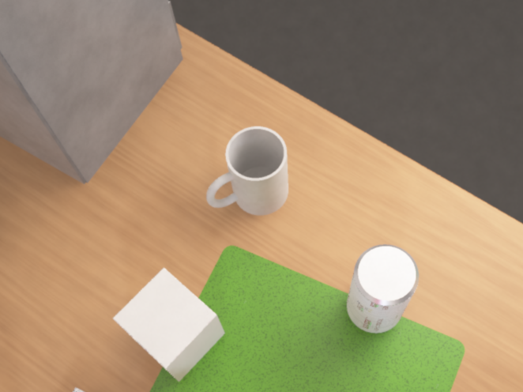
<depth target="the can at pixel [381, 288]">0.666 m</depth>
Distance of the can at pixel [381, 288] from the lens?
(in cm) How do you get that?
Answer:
Depth = 66.6 cm, as given
No estimate is needed, so the answer is 66.6 cm.
